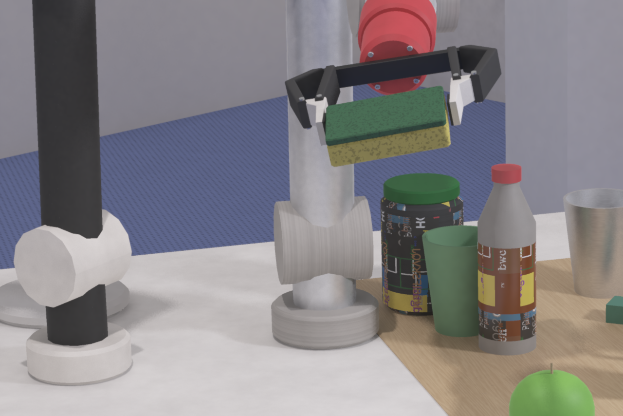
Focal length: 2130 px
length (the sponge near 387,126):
0.1 m
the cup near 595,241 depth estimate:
2.31 m
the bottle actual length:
0.19 m
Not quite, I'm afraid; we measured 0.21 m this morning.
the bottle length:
0.21 m
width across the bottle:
0.06 m
